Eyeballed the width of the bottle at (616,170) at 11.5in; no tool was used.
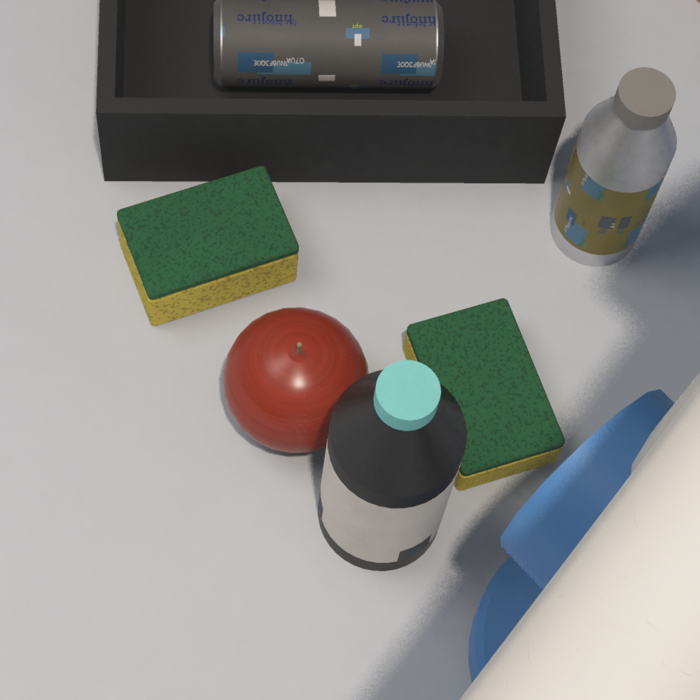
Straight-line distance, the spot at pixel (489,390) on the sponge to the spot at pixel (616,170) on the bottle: 5.4in.
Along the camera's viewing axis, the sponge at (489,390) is 38.4in out.
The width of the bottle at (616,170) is 2in.
